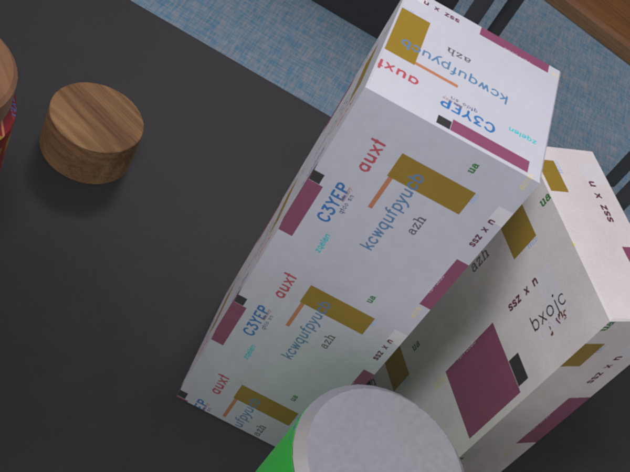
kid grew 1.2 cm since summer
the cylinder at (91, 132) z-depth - 54.1 cm.
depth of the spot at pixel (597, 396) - 61.2 cm.
